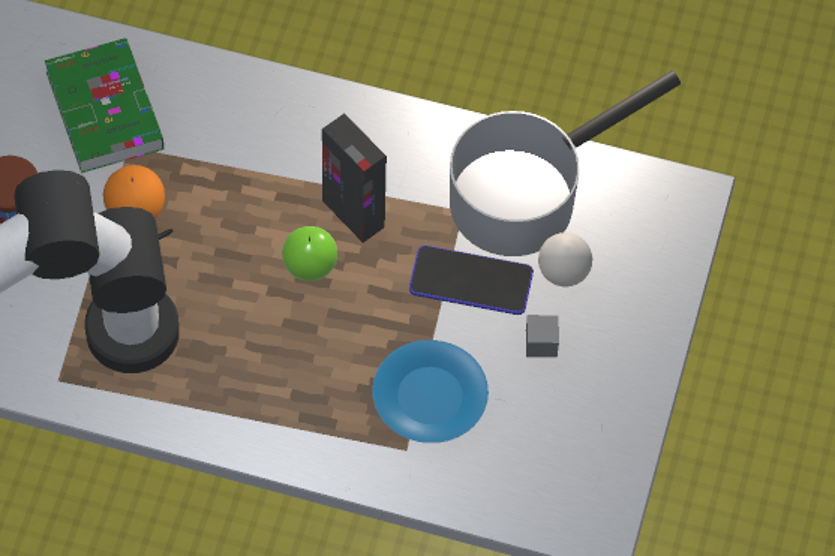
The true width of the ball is 0.07 metres.
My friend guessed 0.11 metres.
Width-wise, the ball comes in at 0.07 metres.
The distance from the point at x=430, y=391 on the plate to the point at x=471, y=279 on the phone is 0.17 metres.
